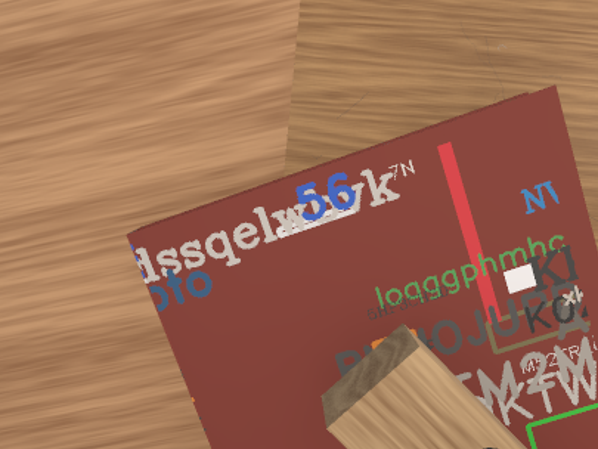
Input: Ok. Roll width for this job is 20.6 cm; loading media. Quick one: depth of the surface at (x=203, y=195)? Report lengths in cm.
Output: 16.1
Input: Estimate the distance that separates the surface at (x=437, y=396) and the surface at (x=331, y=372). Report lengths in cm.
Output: 3.2
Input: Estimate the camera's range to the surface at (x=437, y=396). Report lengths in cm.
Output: 13.5
